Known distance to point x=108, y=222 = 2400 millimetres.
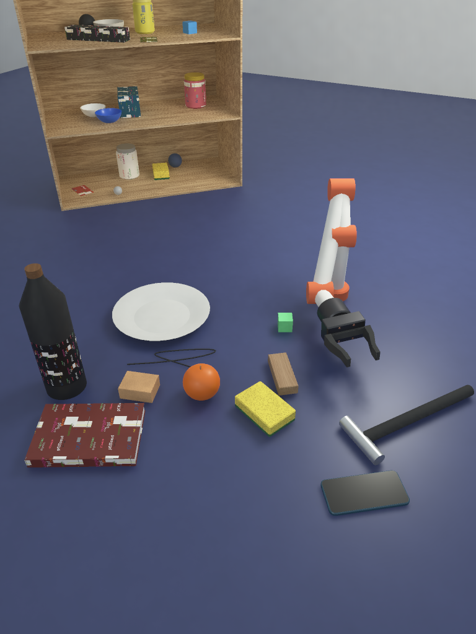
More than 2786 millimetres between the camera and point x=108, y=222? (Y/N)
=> N
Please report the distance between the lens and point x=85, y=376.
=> 1562 millimetres
